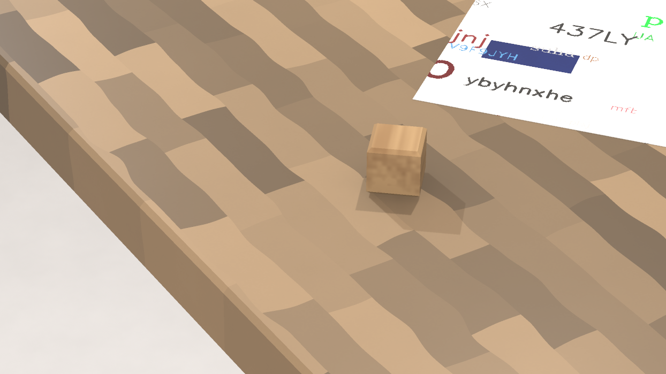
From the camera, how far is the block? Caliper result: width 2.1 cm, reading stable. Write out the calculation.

Physical span = 2.1 cm (from the question)
Opposite edges: (367, 157), (425, 162)
Span in pixels = sqrt((425 - 367)**2 + (162 - 157)**2) = 58 px
Focal length ~ 2090 px
Depth = focal length * physical span / span in pixels = 2090 * 2.1 / 58 = 75.7 cm
